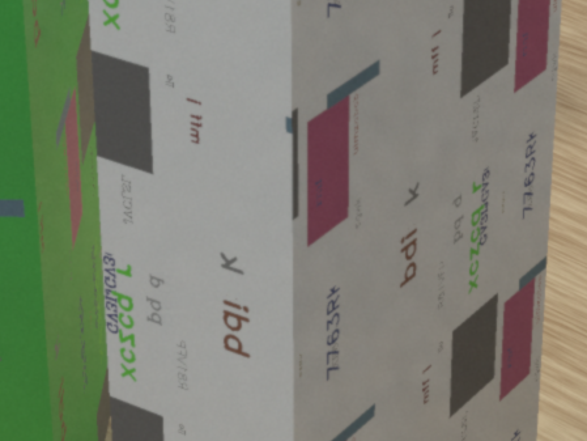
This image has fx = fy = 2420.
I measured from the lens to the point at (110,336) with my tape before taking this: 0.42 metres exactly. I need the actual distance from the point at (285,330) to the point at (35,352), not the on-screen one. 0.1 metres
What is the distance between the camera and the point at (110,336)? 0.42 metres
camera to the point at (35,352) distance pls 0.48 metres
